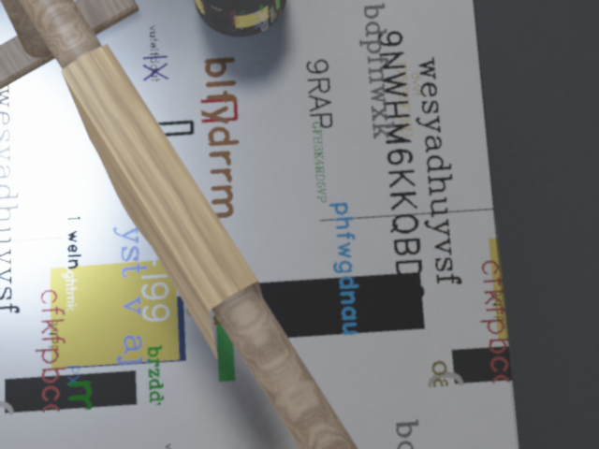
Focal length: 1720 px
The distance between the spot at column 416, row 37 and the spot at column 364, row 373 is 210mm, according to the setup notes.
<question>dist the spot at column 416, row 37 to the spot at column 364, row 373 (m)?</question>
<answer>0.21 metres</answer>
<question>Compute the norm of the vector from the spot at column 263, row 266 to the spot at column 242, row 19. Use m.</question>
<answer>0.15 metres</answer>
